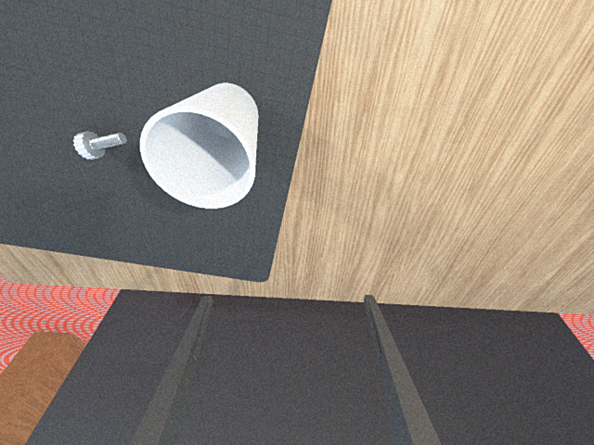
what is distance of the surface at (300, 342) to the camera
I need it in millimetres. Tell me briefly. Maybe 634 mm.
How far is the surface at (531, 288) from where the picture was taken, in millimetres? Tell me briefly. It's roughly 390 mm from the lens.
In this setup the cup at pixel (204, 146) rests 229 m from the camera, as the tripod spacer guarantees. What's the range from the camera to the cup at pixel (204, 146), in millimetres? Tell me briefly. I think there's been a mix-up: it looks like 229 mm, not 229 m.
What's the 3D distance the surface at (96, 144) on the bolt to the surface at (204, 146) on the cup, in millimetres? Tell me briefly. Roughly 105 mm.
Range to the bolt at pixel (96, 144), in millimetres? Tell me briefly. Maybe 246 mm.
